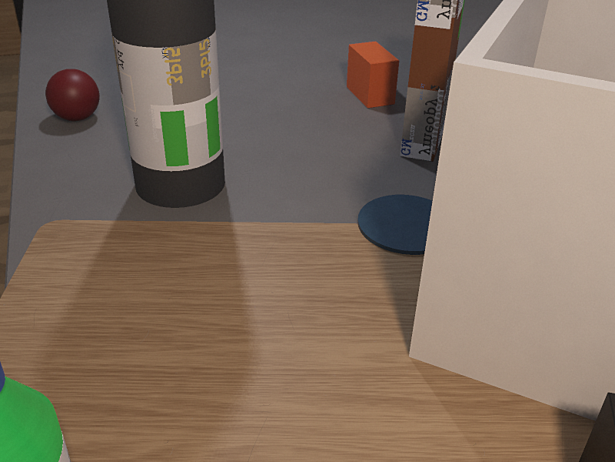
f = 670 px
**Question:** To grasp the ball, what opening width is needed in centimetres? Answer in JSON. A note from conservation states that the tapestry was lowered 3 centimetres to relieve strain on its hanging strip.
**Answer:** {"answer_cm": 5.7}

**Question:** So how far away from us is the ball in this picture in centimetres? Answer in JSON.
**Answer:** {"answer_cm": 73.3}

